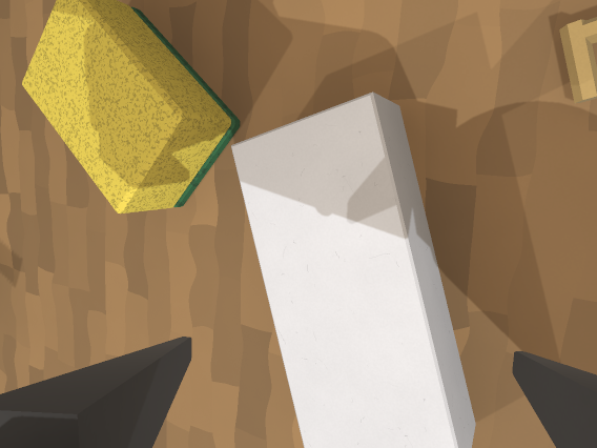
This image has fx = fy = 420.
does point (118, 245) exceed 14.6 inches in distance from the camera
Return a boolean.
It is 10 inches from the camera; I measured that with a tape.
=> false
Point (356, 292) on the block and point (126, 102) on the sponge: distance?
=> 4.9 inches
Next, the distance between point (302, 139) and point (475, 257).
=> 3.1 inches
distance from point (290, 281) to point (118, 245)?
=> 5.7 inches
